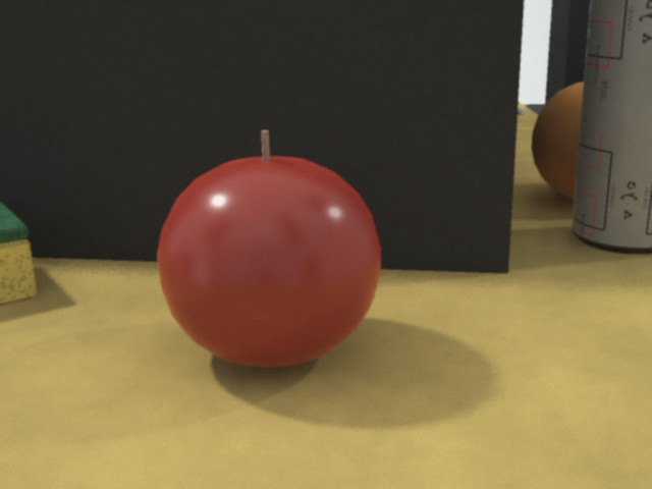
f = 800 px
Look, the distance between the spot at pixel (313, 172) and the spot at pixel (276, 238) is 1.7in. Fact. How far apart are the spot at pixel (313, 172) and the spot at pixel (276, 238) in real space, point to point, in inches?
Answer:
1.7
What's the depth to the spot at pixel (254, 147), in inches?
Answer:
19.4
